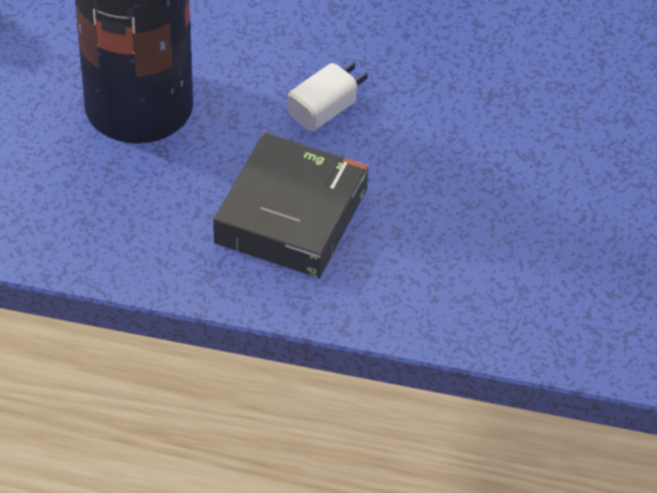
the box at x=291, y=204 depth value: 5.2 feet
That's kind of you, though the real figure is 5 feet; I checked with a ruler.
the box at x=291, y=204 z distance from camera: 5 feet
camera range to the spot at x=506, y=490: 7.5 feet
